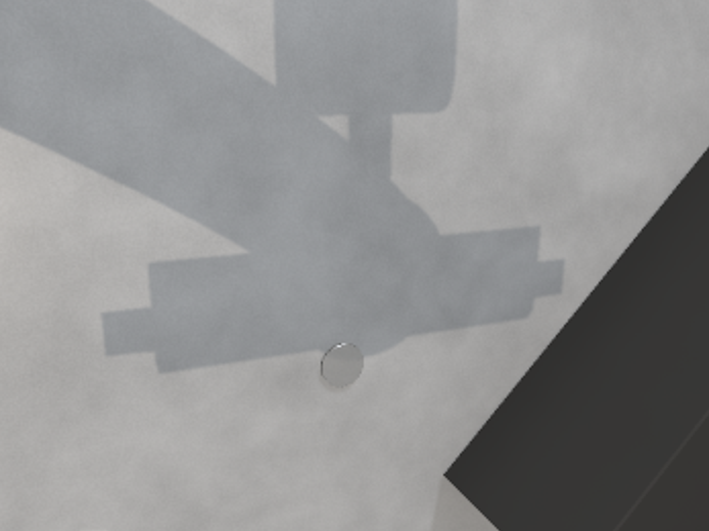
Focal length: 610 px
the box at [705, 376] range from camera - 22.5 cm.
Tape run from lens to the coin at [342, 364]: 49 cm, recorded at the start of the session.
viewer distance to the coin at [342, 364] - 49 cm.
